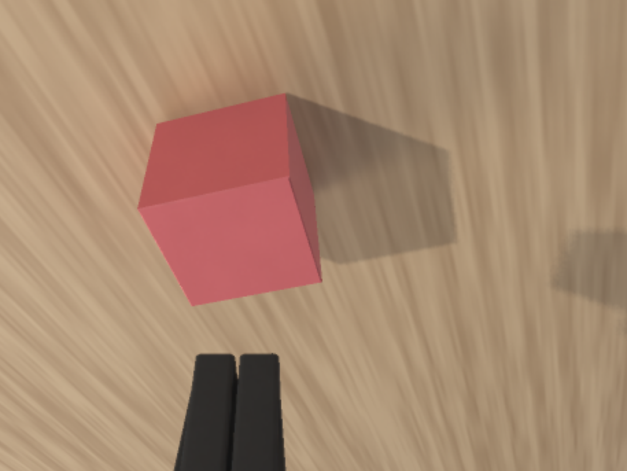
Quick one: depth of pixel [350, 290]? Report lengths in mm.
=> 218 mm
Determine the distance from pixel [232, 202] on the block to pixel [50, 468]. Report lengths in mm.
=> 234 mm
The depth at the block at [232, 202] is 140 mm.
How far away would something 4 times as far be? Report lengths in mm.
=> 560 mm
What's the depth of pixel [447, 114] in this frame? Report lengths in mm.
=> 171 mm
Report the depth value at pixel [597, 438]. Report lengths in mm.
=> 306 mm
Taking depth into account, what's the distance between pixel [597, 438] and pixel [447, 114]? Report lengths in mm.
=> 215 mm
